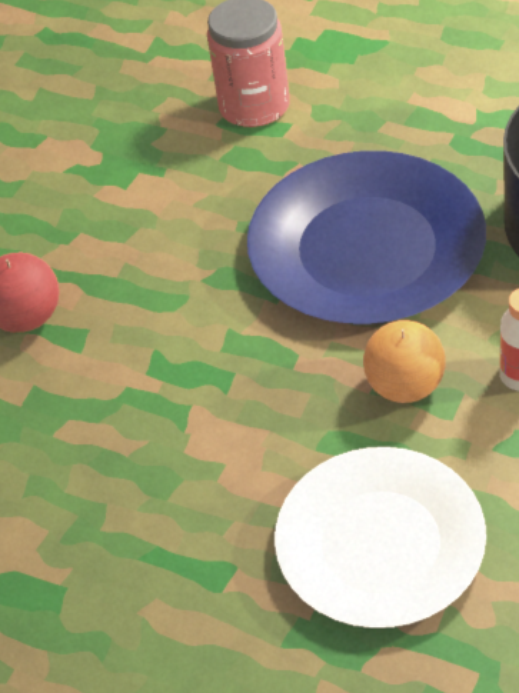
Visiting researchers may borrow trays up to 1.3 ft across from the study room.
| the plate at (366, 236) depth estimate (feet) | 5.1 |
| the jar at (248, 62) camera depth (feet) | 5.3 |
